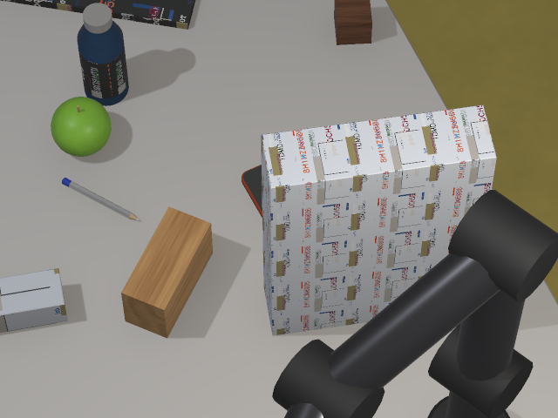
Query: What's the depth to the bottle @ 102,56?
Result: About 2.2 m
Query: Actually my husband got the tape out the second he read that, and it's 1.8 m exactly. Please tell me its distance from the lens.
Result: 1.8 m
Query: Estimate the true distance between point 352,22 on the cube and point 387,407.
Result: About 0.4 m
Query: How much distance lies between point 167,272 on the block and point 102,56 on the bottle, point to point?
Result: About 0.2 m
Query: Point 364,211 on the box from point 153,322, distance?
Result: About 0.2 m
